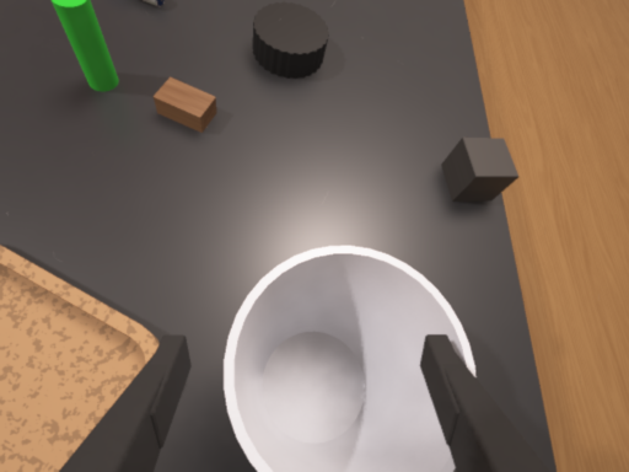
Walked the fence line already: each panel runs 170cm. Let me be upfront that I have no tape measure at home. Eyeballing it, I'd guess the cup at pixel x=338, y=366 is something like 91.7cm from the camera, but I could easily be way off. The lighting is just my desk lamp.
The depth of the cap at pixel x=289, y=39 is 28.2cm.
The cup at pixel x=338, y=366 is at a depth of 20.6cm.
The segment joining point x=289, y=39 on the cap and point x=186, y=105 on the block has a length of 9.4cm.
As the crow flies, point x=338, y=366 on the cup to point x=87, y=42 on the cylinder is 24cm.
